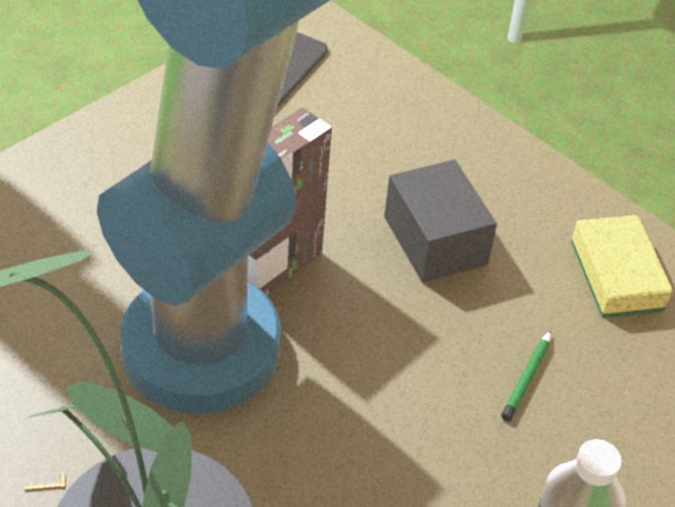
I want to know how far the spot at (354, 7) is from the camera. 256.2 centimeters
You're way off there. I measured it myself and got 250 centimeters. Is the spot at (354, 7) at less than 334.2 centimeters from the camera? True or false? true
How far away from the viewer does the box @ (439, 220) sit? 116.5 centimeters
